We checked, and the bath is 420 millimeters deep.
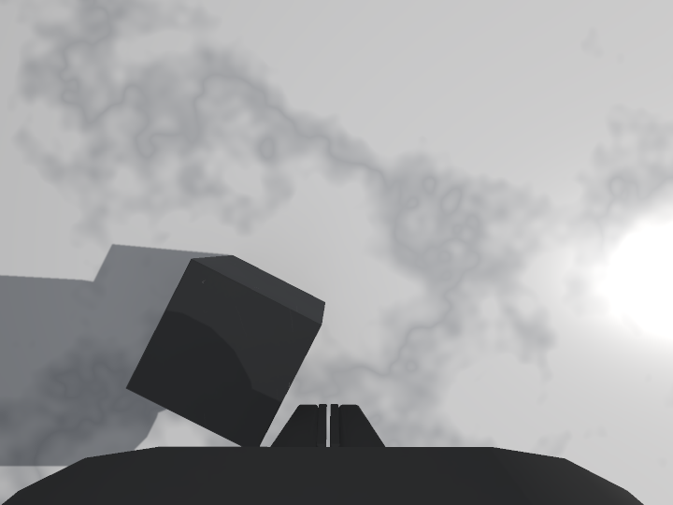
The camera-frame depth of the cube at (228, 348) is 83 millimeters.
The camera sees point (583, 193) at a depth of 118 millimeters.
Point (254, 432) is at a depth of 84 millimeters.
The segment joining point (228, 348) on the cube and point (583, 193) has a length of 123 millimeters.
